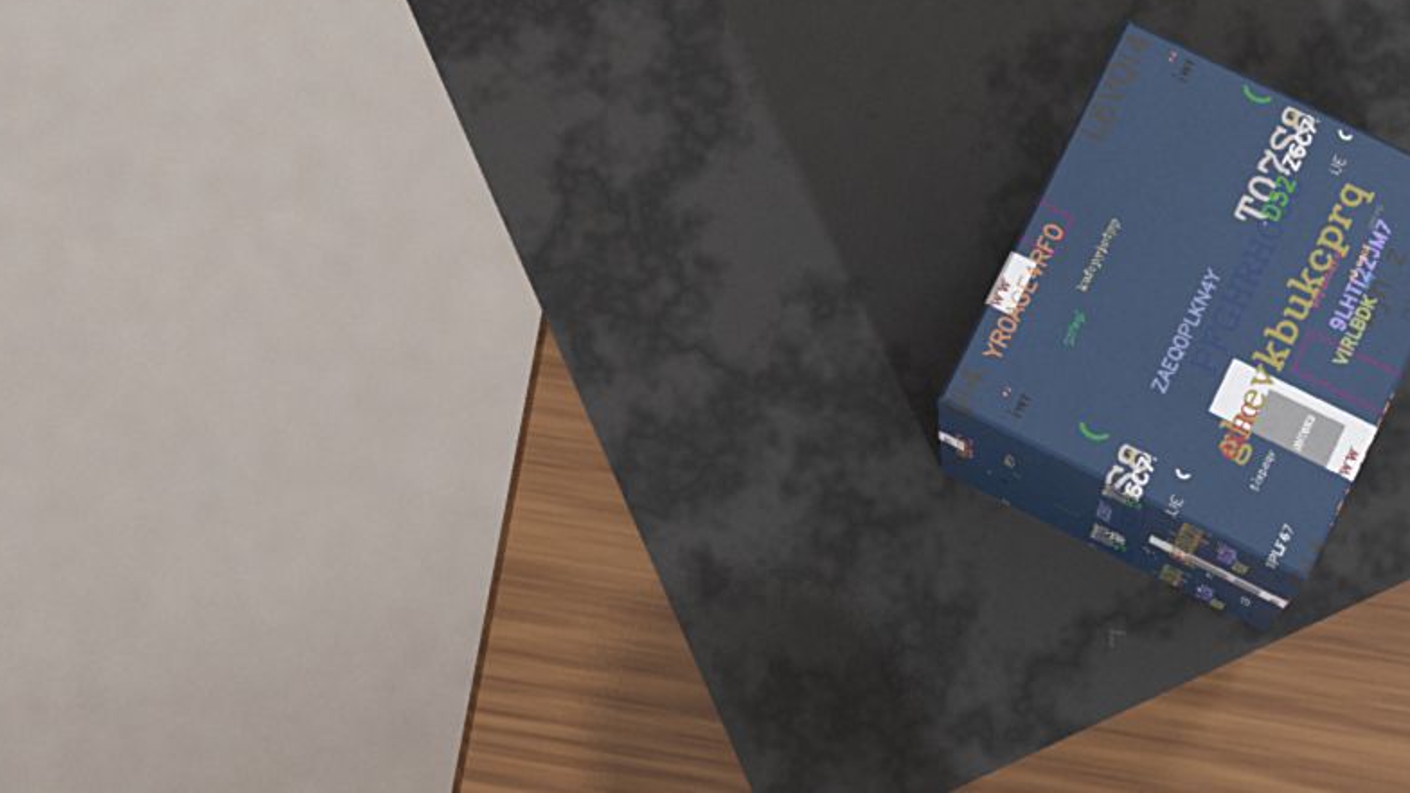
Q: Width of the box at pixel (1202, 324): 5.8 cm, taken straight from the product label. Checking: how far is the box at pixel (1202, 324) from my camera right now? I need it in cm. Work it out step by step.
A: Real size = 5.8 cm (from the question)
Opposite edges: (1021, 235), (1382, 413)
Size in pixels = sqrt((1382 - 1021)^2 + (413 - 235)^2) = 402 px
Focal length: about 3820 px
Depth = focal length * real size / size in pixels = 3820 * 5.8 / 402 = 55.1 cm
